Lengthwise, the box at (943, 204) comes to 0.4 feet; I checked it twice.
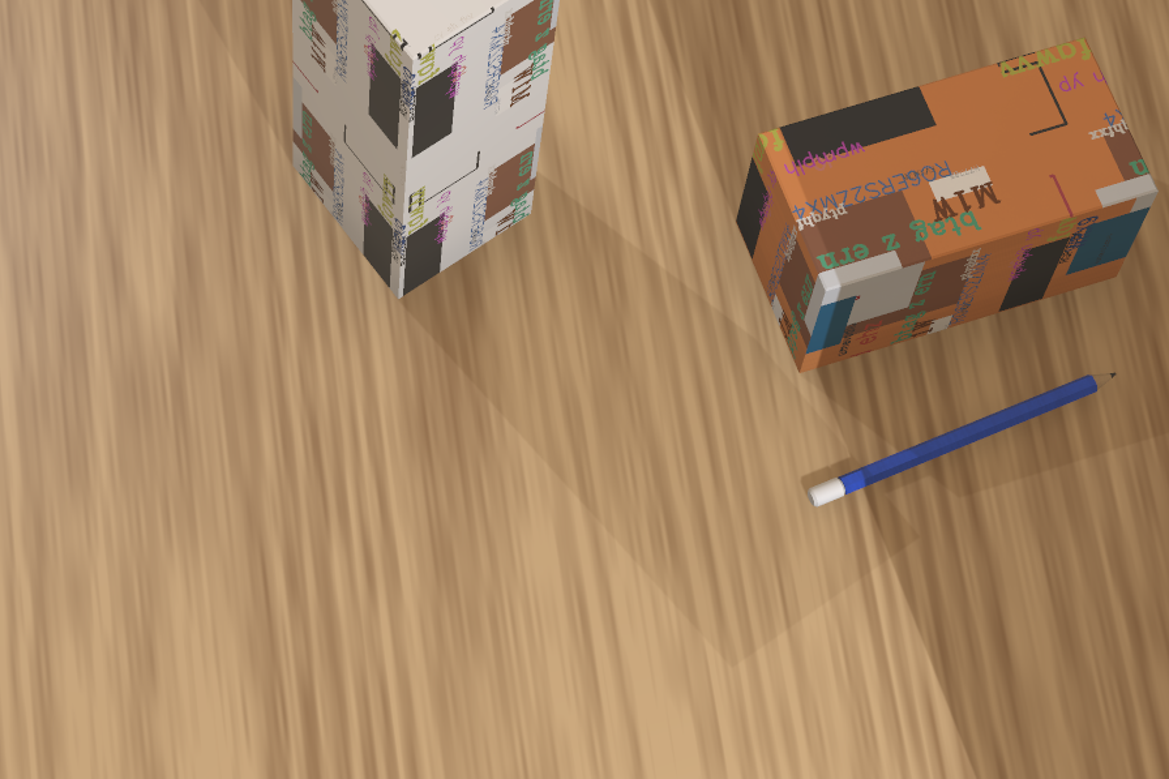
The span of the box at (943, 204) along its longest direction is 0.4 feet.
